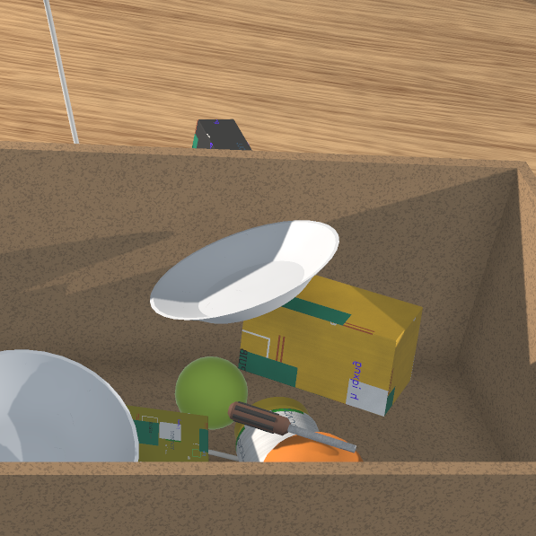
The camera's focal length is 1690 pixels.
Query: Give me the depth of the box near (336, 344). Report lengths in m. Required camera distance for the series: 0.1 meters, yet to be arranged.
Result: 1.35 meters
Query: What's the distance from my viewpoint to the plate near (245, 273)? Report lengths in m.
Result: 1.4 meters
